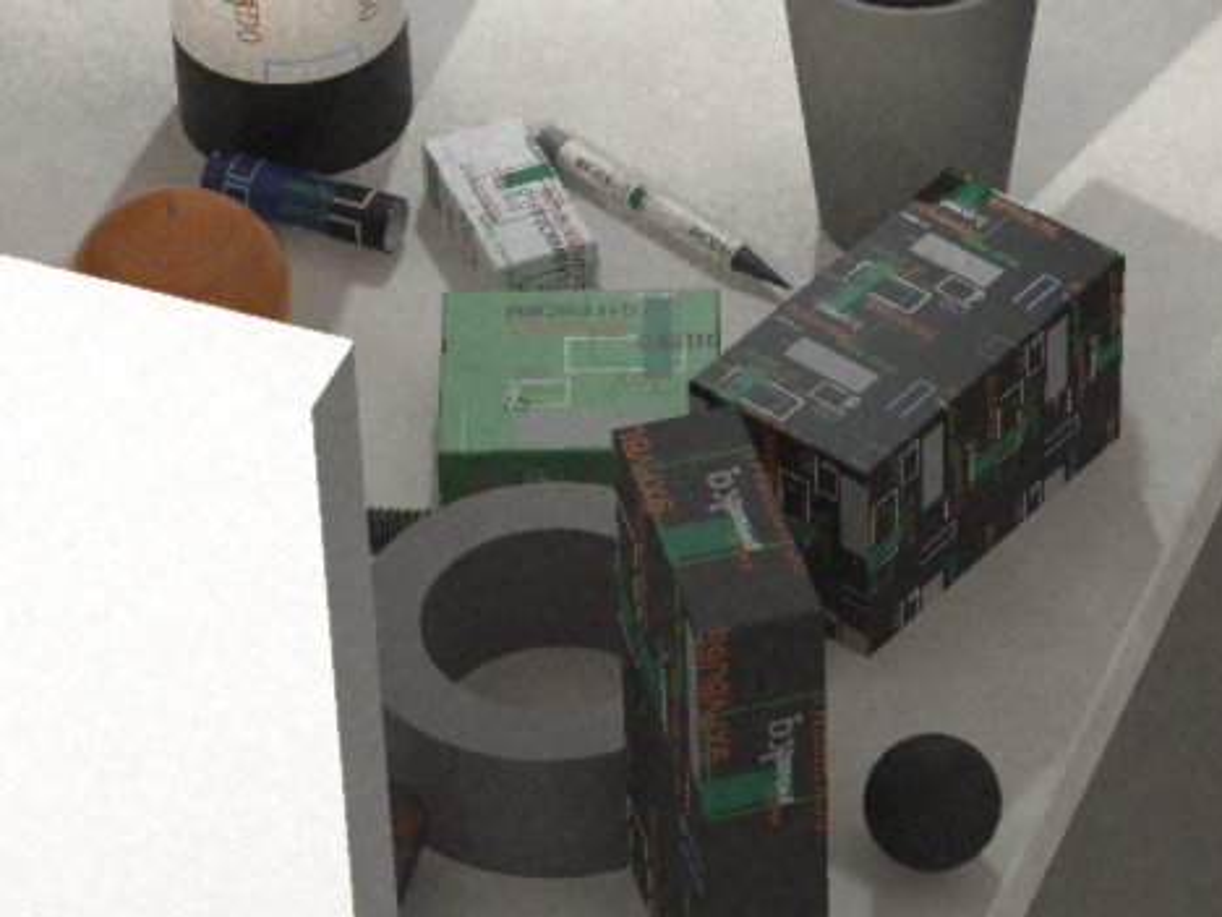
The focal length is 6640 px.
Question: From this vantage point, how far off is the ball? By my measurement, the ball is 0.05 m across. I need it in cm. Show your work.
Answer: Actual span ~ 5.0 cm (your figure)
Edges: (865, 802), (1001, 802)
Apparent span = 1001 - 865 = 136 px
Distance = focal length * actual span / apparent span = 6640 * 5.0 / 136 = 244.1 cm
